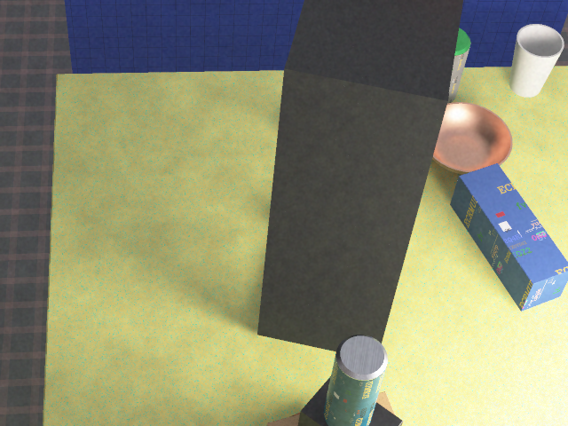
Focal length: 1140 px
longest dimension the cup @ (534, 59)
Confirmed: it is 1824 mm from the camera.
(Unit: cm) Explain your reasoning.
Depth ~ 182.4 cm, as given
Endpoints: (514, 92), (547, 26)
Apparent size = sqrt((547 - 514)**2 + (92 - 26)**2) = 74 px
Real size = depth * apparent size / focal length = 182.4 * 74 / 1140 = 11.8 cm
